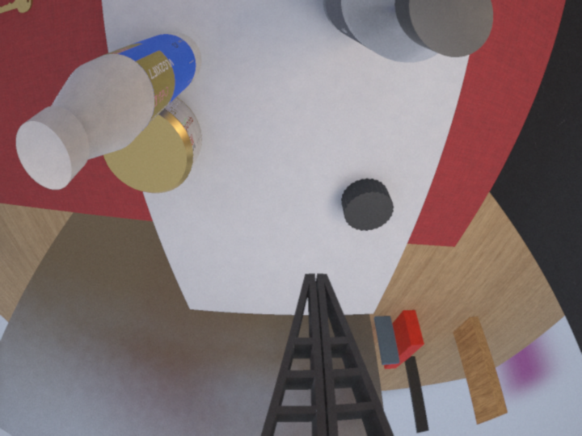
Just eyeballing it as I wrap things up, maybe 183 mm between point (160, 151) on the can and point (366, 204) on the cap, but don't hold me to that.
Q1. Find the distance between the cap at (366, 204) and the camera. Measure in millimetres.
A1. 254 mm

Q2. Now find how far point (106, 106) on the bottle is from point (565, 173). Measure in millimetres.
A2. 522 mm

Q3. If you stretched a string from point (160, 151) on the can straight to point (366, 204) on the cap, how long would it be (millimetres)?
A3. 180 mm

